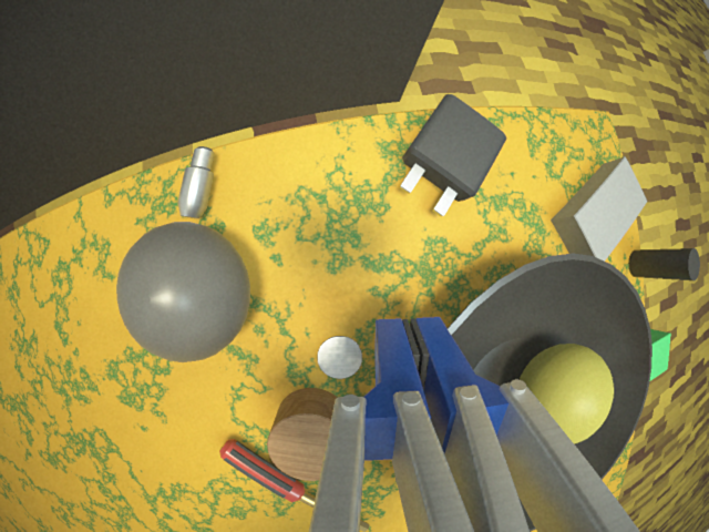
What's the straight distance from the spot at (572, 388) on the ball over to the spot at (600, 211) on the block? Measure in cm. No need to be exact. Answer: about 11 centimeters
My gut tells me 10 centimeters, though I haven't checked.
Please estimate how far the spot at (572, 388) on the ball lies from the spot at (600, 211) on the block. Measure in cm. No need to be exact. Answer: about 11 centimeters
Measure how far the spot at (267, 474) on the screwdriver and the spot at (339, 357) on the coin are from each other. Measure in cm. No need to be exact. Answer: about 9 centimeters
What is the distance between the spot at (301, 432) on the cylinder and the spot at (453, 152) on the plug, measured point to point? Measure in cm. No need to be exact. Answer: about 16 centimeters
